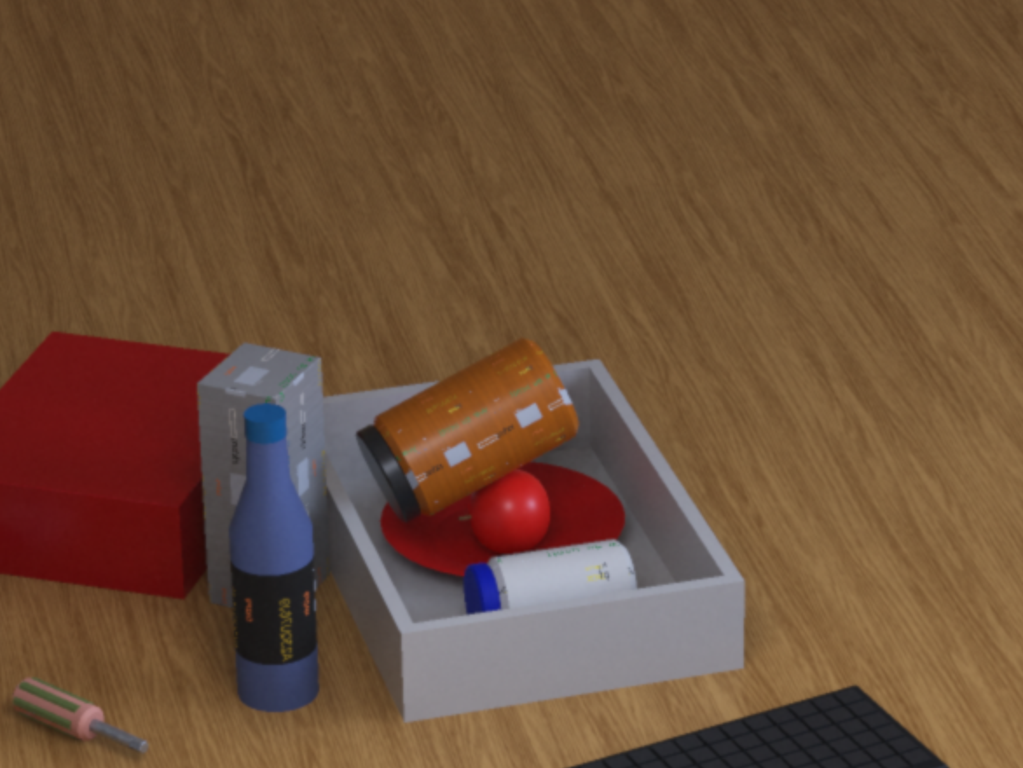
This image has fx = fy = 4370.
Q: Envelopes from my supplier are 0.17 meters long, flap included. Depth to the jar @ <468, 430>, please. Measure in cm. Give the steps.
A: Physical span: about 15.9 cm
Opposite edges: (375, 480), (560, 381)
Apparent span = sqrt((560 - 375)^2 + (480 - 381)^2) = 210 px
Depth = focal length * physical span / apparent span = 4370 * 15.9 / 210 = 330.9 cm
